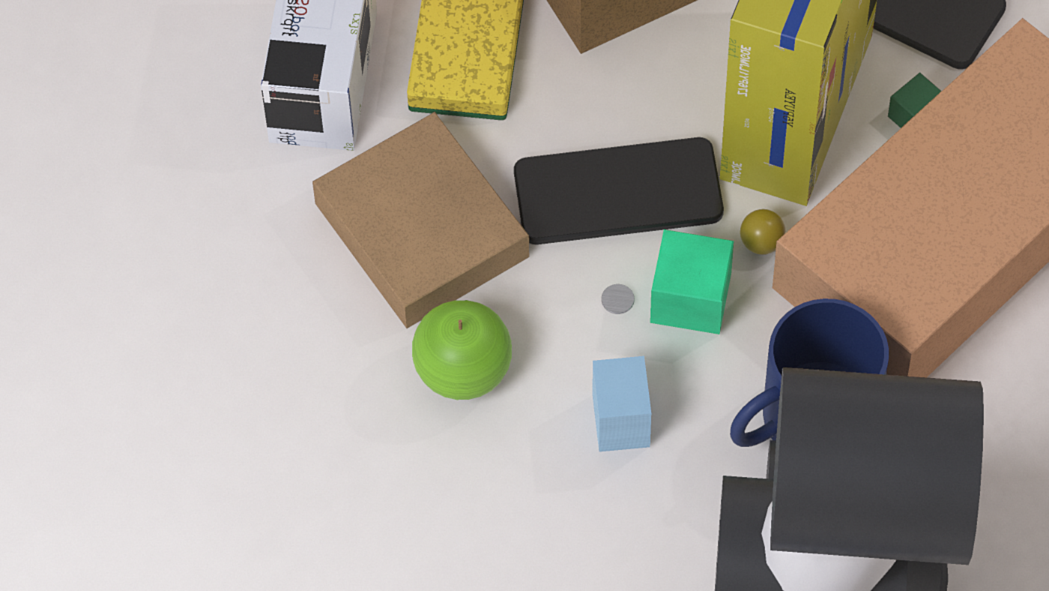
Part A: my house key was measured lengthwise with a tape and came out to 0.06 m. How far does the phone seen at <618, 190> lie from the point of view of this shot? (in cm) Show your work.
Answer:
Real size ~ 14.3 cm
Endpoints: (518, 202), (718, 178)
Apparent size = sqrt((718 - 518)**2 + (202 - 178)**2) = 201 px
Focal length ~ 3640 px
Distance = focal length * real size / apparent size = 3640 * 14.3 / 201 = 259.0 cm
